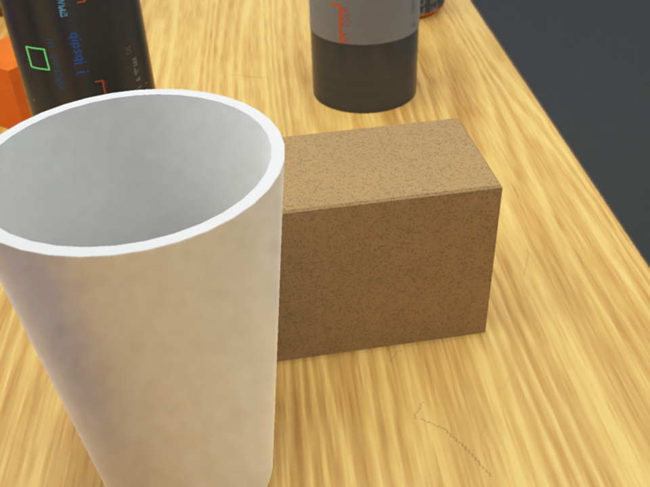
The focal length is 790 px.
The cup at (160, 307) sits 16.6 centimetres from the camera.
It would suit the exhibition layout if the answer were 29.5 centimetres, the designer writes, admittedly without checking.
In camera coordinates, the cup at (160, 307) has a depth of 16.6 centimetres.
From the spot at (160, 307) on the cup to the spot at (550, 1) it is 233 centimetres.
